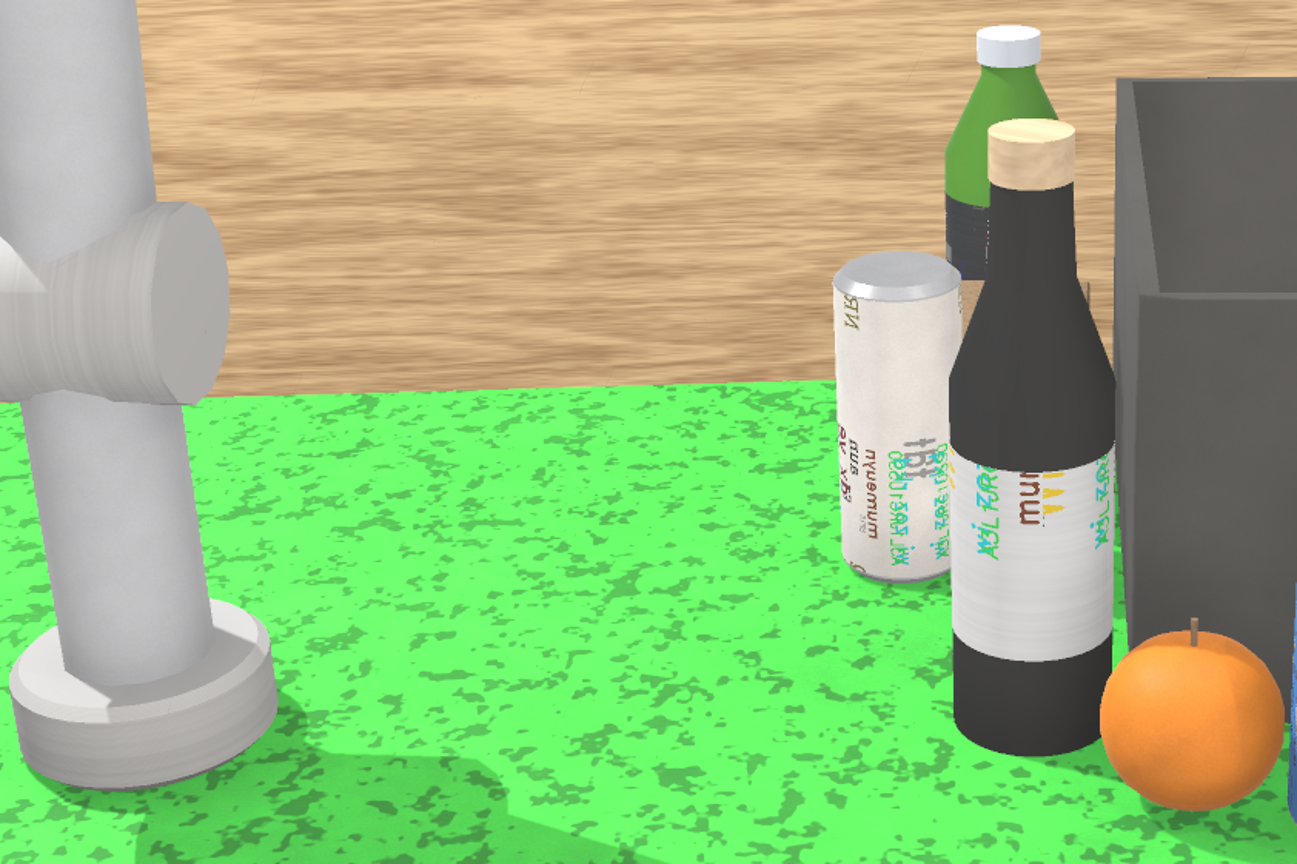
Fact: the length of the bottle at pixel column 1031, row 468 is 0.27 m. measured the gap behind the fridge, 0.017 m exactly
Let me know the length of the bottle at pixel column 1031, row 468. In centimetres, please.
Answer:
27 cm.
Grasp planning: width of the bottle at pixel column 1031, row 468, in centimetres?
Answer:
6.7 cm.
